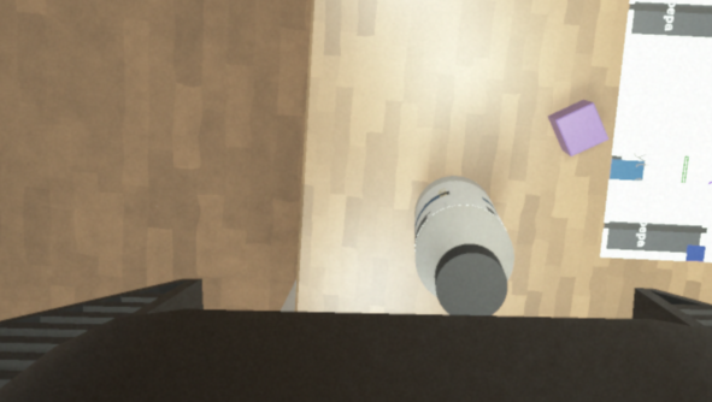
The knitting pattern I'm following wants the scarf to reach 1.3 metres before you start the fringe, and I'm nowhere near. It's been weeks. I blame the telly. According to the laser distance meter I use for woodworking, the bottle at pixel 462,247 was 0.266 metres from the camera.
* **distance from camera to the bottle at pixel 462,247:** 0.266 metres.
